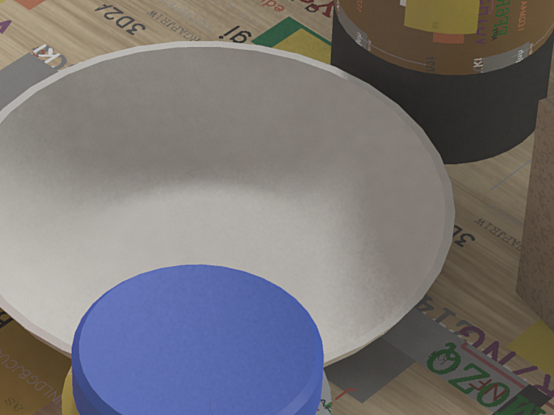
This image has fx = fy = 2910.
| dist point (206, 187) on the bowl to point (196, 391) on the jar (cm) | 23.9 |
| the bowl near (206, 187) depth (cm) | 96.9 |
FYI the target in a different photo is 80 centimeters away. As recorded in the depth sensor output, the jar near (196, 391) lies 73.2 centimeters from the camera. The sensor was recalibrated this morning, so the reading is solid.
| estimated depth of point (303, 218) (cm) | 95.4 |
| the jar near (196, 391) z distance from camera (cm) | 73.2 |
